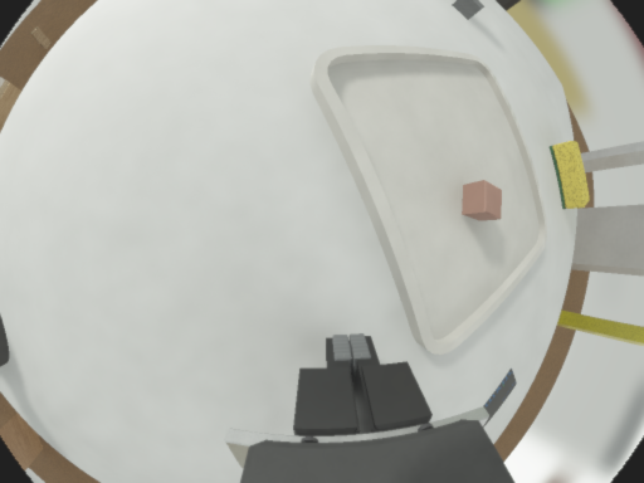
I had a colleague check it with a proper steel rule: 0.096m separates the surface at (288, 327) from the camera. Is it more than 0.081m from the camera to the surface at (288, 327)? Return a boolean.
True
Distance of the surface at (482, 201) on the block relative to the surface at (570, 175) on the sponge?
I get 0.211m.
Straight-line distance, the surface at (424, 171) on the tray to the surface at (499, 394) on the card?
I get 0.221m.
